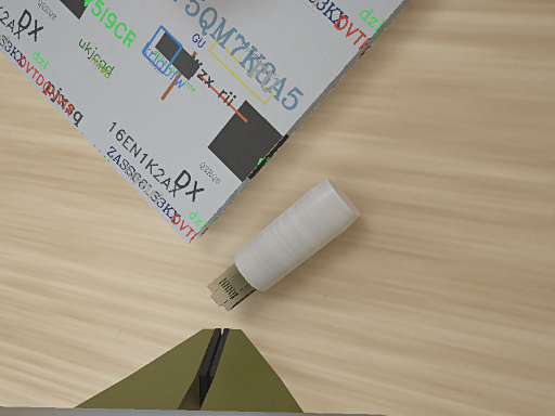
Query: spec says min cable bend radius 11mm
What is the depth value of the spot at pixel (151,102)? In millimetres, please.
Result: 121mm.
